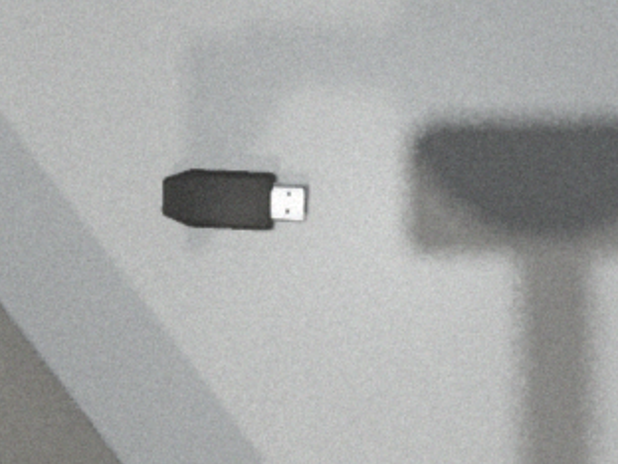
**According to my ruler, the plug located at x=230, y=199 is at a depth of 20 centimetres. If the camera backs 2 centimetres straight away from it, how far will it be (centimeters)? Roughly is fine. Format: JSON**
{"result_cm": 22}

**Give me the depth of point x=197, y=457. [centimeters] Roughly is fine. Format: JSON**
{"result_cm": 21}

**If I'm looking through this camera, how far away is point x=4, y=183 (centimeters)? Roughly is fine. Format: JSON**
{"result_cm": 21}

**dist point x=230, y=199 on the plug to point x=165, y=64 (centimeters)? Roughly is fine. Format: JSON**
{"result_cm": 3}

